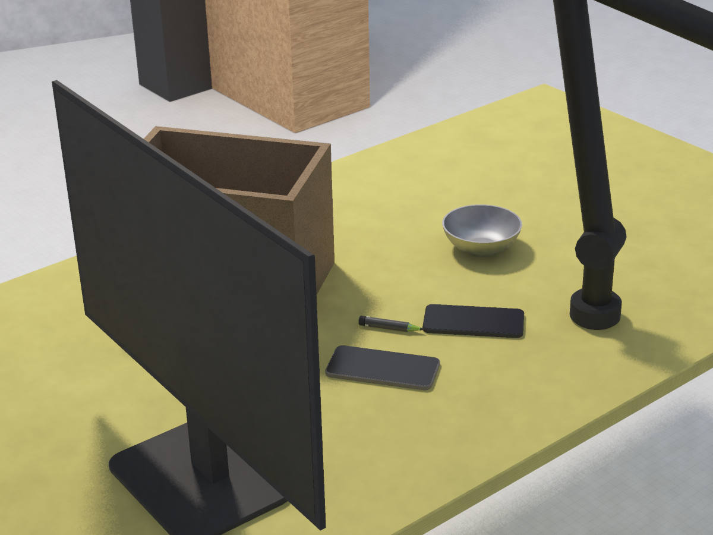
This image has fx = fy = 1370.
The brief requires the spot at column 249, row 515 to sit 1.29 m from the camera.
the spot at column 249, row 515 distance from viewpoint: 1.74 m
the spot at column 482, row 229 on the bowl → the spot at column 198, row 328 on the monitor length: 0.84 m
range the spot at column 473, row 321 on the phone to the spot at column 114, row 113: 2.82 m
